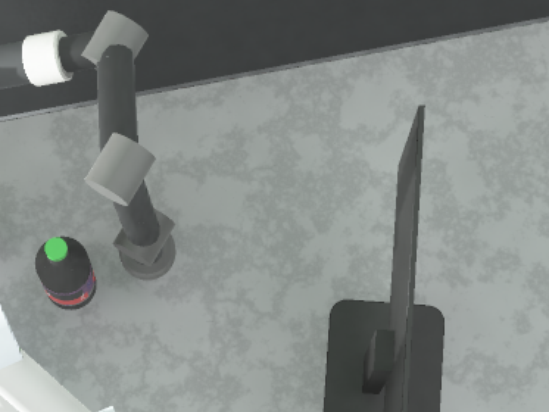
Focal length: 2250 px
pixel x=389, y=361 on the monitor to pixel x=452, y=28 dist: 1.17 meters
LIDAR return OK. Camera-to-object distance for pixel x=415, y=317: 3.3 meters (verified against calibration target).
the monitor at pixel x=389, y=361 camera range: 3.02 meters
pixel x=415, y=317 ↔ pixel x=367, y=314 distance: 0.07 meters
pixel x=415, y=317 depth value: 3.3 meters
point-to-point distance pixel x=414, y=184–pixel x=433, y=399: 0.52 meters
